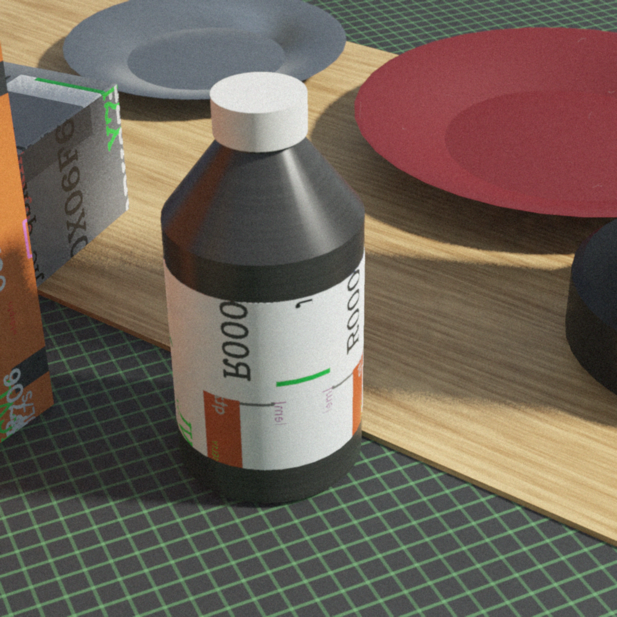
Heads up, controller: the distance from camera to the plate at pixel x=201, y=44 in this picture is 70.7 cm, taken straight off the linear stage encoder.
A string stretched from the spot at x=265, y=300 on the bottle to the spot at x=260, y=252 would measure 1.5 cm.
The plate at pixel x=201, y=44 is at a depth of 70.7 cm.
